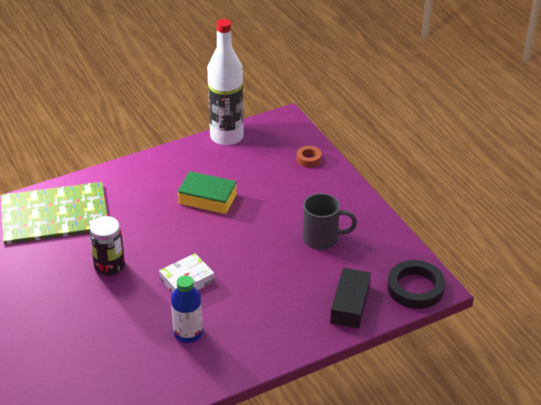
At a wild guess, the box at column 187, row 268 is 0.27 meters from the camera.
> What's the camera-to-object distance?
2.24 meters
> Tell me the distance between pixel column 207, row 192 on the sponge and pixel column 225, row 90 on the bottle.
0.24 meters
